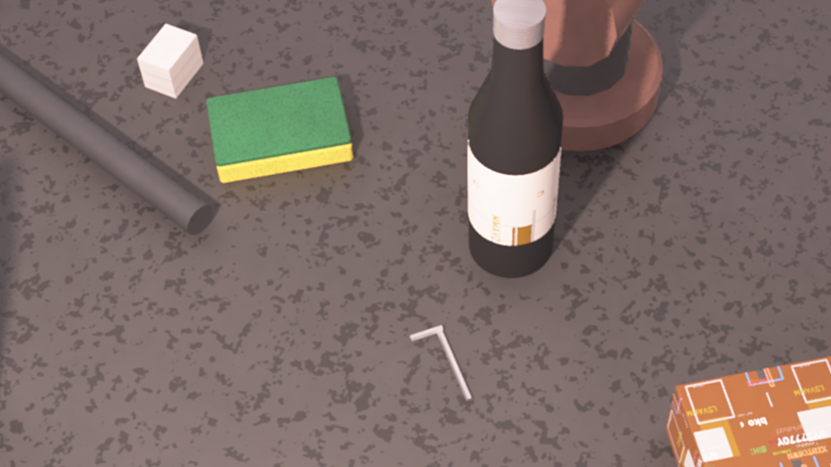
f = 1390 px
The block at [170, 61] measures 4.1 cm across.
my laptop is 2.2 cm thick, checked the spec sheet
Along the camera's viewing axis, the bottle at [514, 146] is 85.4 cm out.
